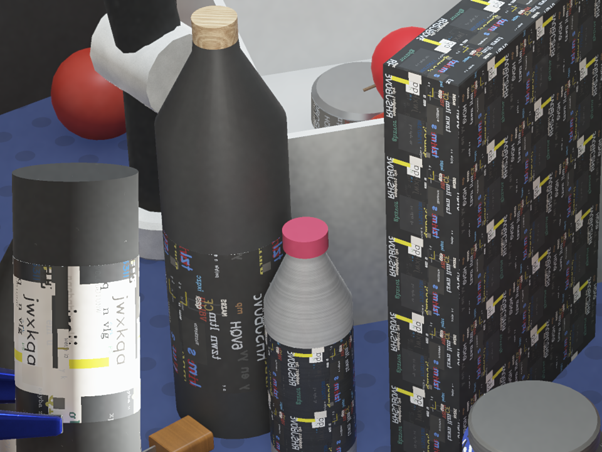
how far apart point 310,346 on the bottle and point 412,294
0.08 m
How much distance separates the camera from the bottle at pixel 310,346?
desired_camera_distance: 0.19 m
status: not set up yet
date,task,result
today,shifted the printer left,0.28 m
1.7 m
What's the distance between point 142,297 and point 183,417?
0.17 m
